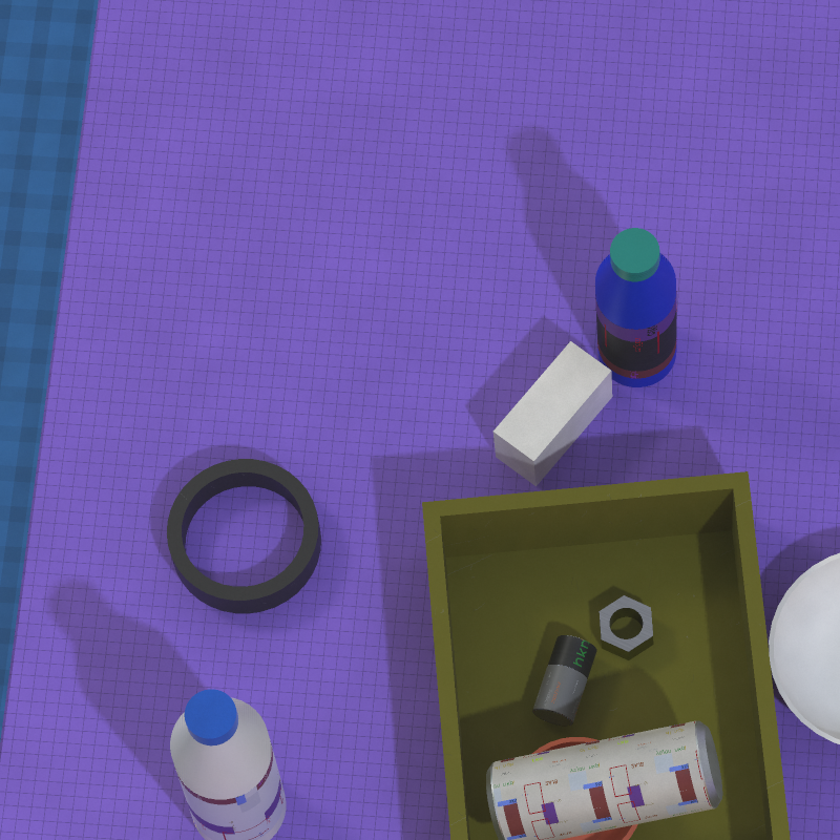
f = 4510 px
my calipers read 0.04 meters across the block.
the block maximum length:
0.08 meters
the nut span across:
0.03 meters
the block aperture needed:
0.04 meters
